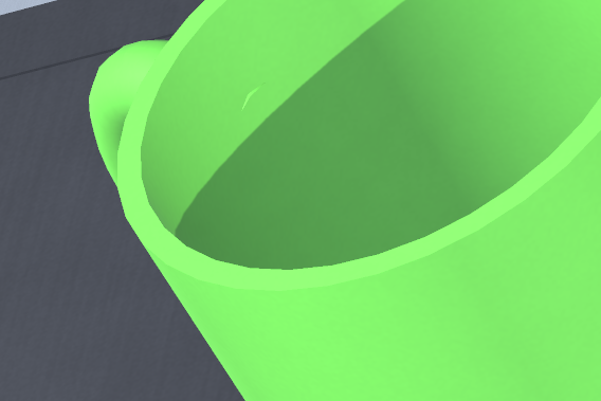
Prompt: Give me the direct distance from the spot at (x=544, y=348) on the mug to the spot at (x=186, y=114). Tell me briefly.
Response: It's about 6 centimetres.

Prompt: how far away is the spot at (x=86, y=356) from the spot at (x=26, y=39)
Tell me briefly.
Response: Roughly 8 centimetres in a straight line.

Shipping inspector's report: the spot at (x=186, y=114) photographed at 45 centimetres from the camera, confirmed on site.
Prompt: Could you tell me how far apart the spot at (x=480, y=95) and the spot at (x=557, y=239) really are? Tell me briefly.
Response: I get 7 centimetres.

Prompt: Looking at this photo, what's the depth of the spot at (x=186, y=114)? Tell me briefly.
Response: It's 45 centimetres away.

